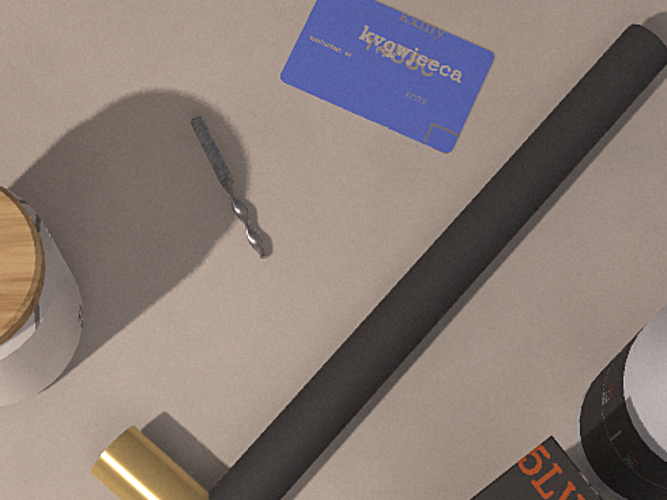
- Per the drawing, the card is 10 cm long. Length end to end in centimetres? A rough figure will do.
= 10
